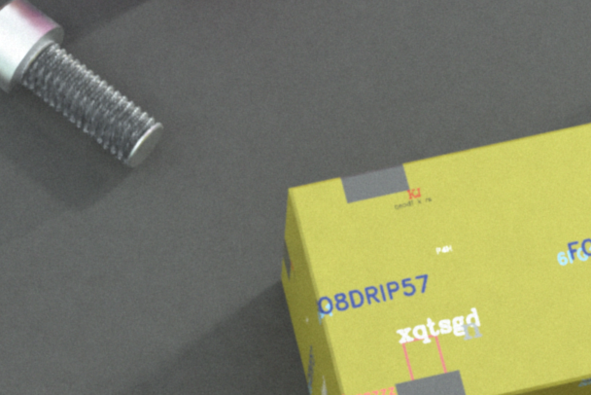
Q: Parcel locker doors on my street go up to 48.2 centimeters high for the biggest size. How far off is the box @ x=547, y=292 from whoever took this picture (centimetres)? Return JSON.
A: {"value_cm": 65.4}
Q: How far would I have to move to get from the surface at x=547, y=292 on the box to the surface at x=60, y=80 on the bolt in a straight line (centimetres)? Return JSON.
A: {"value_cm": 16.3}
